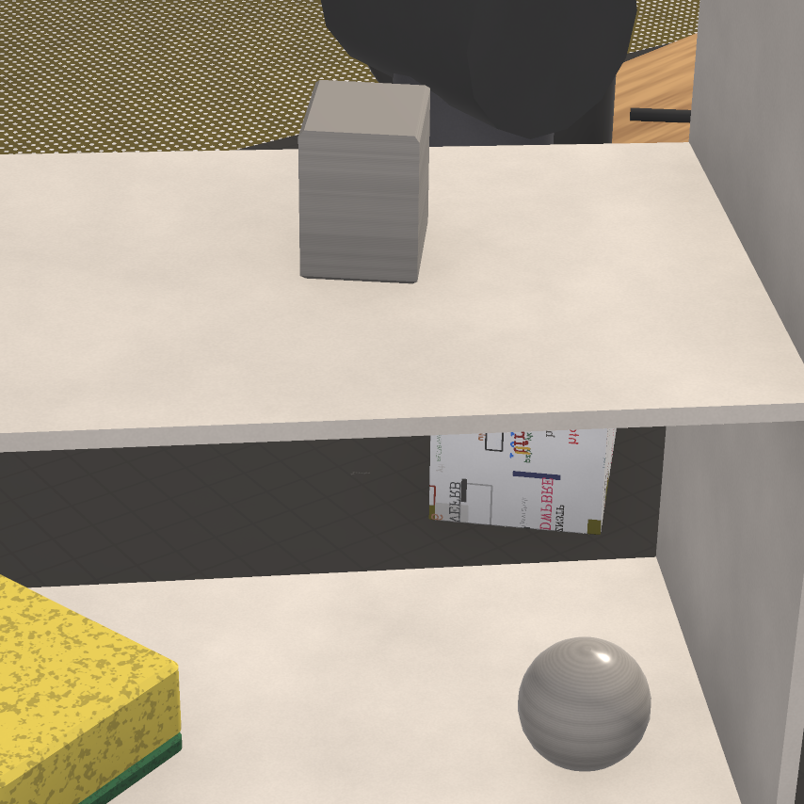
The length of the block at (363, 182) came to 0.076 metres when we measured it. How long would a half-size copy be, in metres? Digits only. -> 0.038
